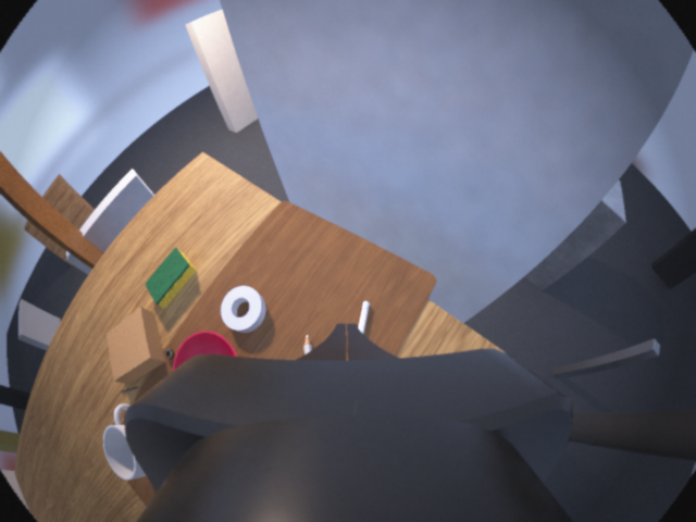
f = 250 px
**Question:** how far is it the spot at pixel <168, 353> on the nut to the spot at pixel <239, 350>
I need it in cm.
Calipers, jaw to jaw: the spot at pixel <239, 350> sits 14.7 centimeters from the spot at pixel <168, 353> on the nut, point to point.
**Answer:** 14.7

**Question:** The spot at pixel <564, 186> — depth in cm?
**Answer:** 26.2

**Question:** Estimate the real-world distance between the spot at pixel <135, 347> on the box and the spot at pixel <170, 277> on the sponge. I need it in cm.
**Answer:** 14.3

